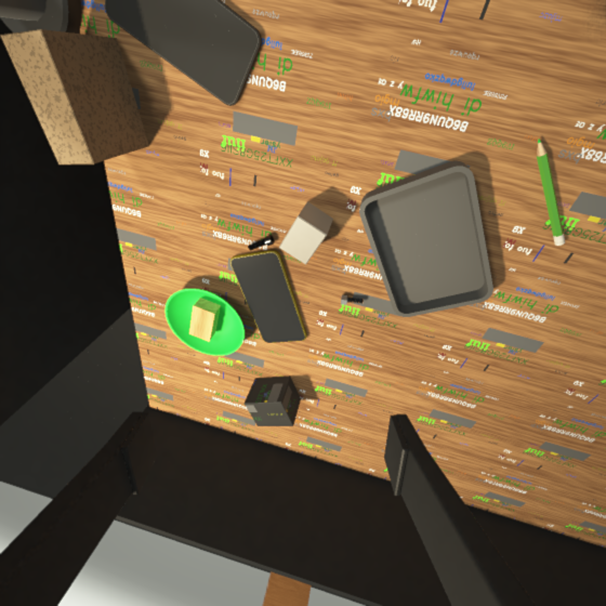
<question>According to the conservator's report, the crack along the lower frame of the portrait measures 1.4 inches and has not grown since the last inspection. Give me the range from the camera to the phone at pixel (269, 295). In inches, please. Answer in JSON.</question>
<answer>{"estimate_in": 18.3}</answer>
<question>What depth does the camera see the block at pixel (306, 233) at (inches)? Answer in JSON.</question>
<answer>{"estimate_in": 13.9}</answer>
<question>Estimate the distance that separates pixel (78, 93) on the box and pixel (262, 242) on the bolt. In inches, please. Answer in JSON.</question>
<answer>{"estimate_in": 8.8}</answer>
